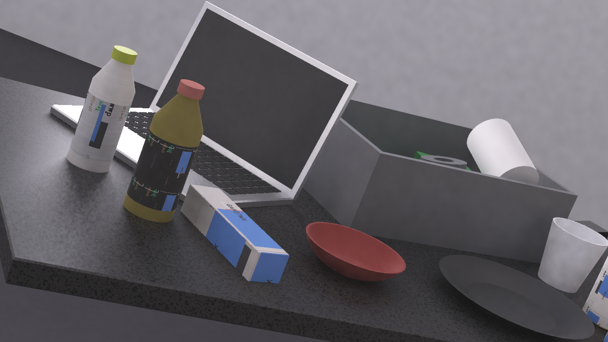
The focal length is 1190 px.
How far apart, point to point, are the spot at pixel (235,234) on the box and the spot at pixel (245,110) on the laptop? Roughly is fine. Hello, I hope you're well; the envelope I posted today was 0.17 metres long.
Estimated: 0.4 metres.
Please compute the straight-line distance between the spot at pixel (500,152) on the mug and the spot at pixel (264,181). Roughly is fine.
My estimate is 0.4 metres.
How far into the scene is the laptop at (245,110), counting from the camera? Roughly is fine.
Depth: 1.7 metres.
